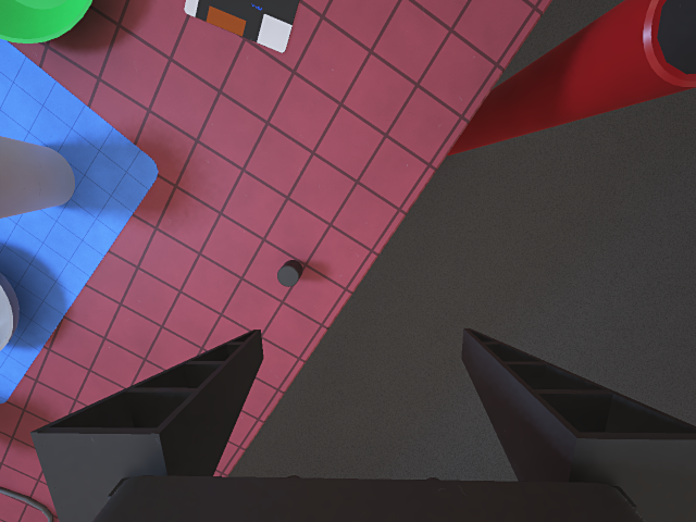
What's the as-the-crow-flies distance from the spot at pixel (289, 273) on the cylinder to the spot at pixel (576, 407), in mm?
223 mm.

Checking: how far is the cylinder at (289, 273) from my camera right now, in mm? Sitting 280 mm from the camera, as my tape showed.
280 mm.

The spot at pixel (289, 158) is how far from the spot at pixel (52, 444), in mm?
243 mm.

